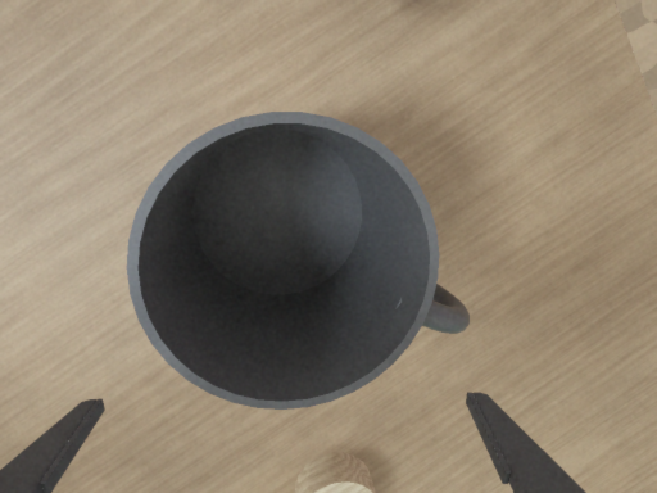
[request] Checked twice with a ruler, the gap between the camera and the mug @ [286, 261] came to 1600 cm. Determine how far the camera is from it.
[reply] It looks closer to 22 cm, so I'd double-check that 1600 cm.
